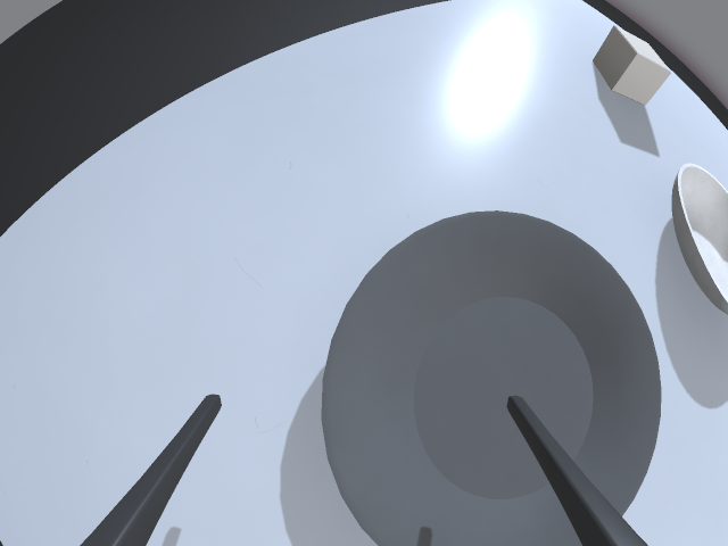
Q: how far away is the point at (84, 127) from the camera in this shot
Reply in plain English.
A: The camera is 111.7 cm from the point at (84, 127).
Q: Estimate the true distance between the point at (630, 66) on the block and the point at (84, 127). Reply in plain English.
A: About 178.4 cm.
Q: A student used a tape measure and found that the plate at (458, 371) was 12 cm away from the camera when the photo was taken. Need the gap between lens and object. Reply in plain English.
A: You said it's 12 cm.
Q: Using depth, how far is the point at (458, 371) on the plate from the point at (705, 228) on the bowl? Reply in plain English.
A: Straight line: 22.8 cm.
